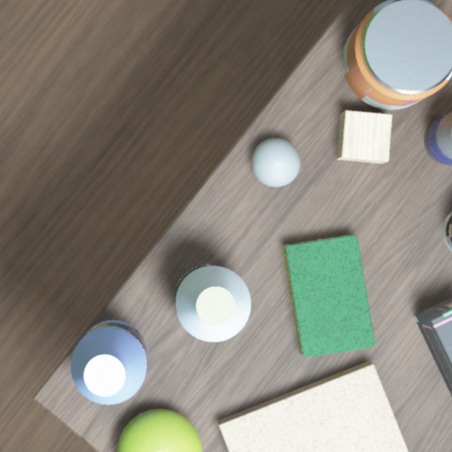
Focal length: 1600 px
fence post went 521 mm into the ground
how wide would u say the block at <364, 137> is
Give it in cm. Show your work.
Distance from the camera: about 137.9 cm
Edges: (339, 135), (389, 139)
Size in pixels = sqrt((389 - 339)^2 + (139 - 135)^2) = 50 px
Actual size = distance from the camera * size in pixels / focal length = 137.9 * 50 / 1600 = 4.3 cm
